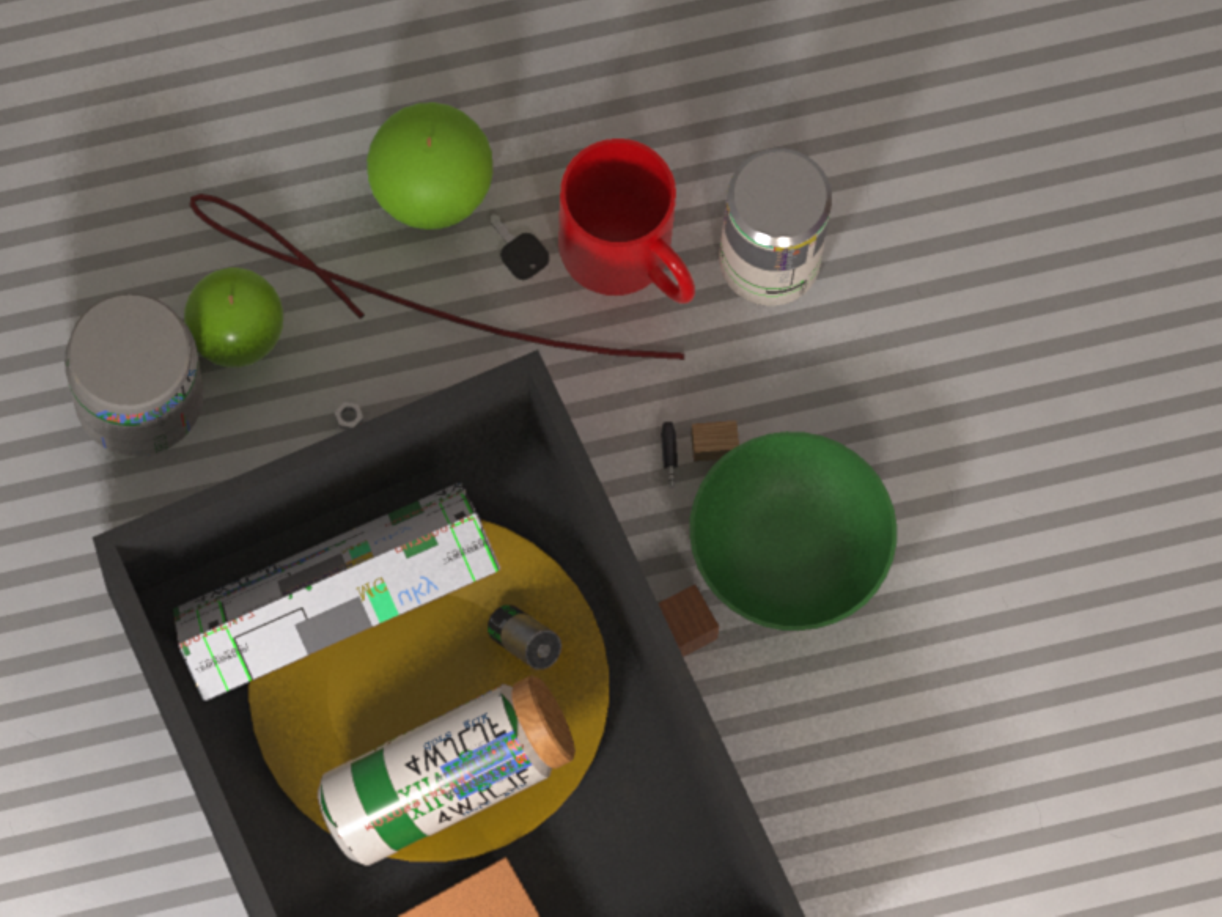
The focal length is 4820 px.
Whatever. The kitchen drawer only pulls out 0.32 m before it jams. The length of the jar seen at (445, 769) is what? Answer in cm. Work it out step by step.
Distance ≈ 294.1 cm
Edges: (329, 827), (562, 713)
Span in the image = √((562 - 329)² + (827 - 713)²) = 259 px
True span = distance × span in the image / focal length = 294.1 × 259 / 4820 = 15.8 cm
